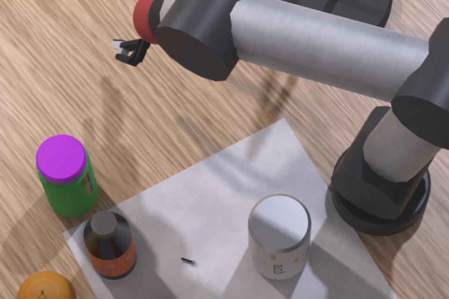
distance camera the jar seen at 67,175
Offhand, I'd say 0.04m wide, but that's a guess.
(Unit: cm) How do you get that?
Real size ~ 6.2 cm
Opposite edges: (42, 184), (91, 167)
Size in pixels = sqrt((91 - 42)**2 + (184 - 167)**2) = 52 px
Focal length ~ 1450 px
Distance = focal length * real size / size in pixels = 1450 * 6.2 / 52 = 172.9 cm
